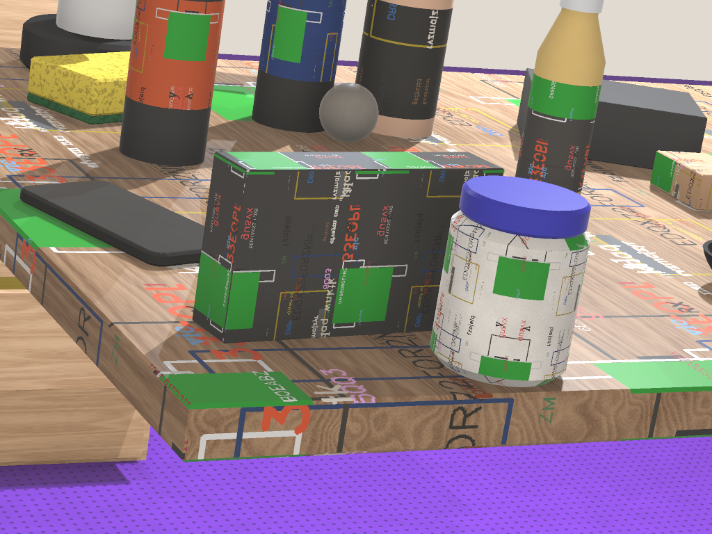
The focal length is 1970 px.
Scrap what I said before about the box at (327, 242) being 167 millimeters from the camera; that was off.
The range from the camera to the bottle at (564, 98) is 1364 millimeters.
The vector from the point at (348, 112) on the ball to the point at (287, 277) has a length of 467 millimeters.
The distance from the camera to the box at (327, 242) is 1031 millimeters.
